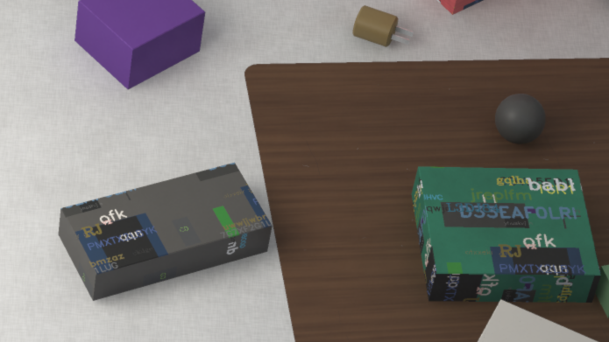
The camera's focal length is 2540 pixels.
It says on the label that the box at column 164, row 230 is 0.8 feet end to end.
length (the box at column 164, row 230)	0.8 feet
